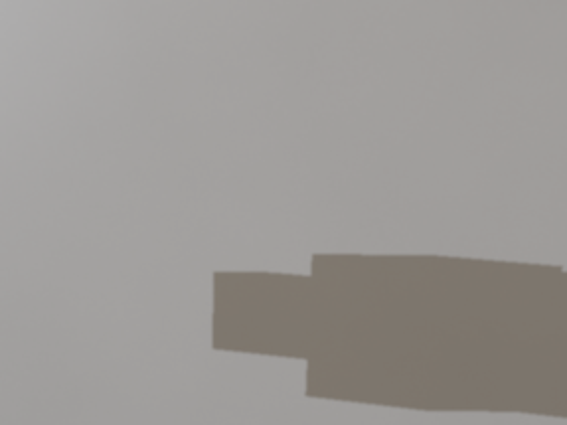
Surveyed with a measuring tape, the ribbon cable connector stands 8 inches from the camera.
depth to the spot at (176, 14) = 7 inches
